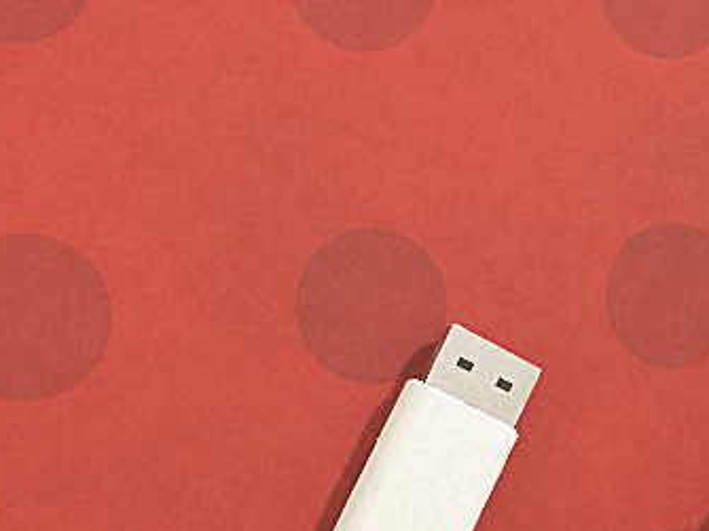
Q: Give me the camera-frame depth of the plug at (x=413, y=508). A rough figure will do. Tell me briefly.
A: The depth of the plug at (x=413, y=508) is 15 cm.
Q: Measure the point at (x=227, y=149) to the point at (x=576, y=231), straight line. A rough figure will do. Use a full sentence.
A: The point at (x=227, y=149) and the point at (x=576, y=231) are 5 cm apart.
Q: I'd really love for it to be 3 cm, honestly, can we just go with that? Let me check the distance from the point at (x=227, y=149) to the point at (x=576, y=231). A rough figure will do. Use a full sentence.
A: The 3D distance between the point at (x=227, y=149) and the point at (x=576, y=231) comes to 5 cm.
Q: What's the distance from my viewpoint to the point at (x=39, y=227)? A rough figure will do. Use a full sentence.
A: Relative to the camera, the point at (x=39, y=227) sits at a depth of 15 cm.
